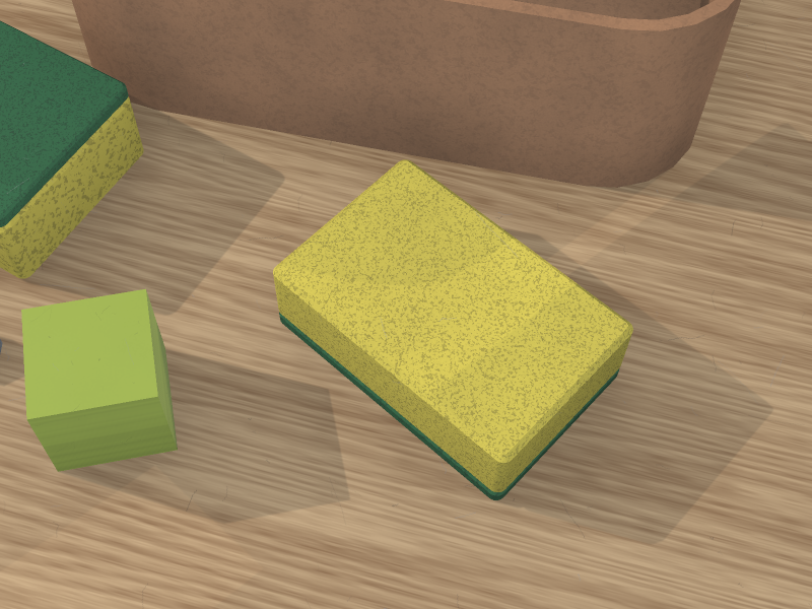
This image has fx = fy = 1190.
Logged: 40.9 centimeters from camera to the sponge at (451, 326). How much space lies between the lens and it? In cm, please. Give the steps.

Depth = 40.9 cm (from the question)
So the depth is 40.9 cm.
